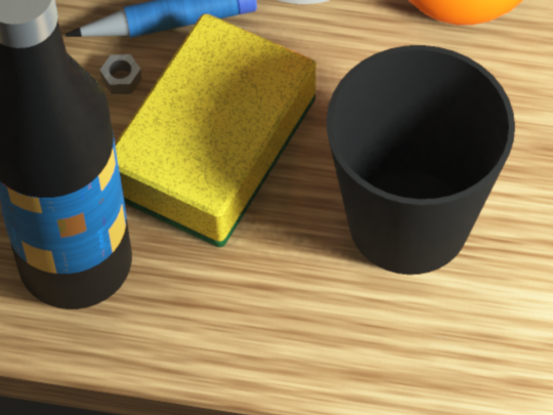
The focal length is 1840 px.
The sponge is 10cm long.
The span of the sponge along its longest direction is 10cm.
